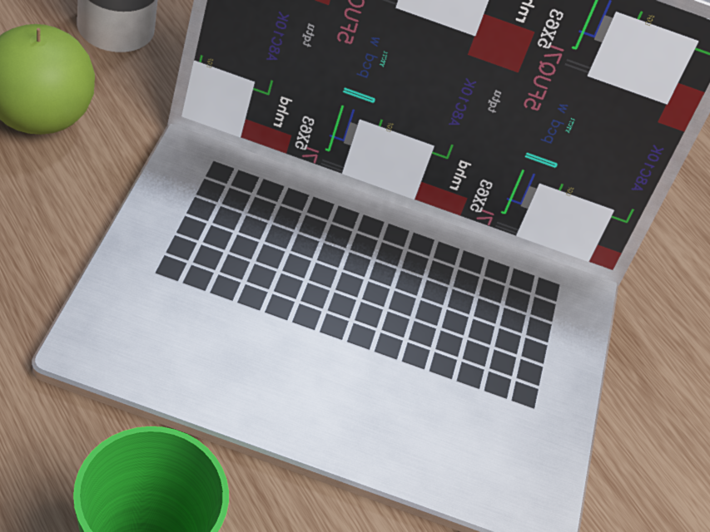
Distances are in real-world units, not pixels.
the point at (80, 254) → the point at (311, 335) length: 164 mm.
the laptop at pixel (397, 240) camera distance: 816 mm.
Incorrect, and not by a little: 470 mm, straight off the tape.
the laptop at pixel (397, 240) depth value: 470 mm.
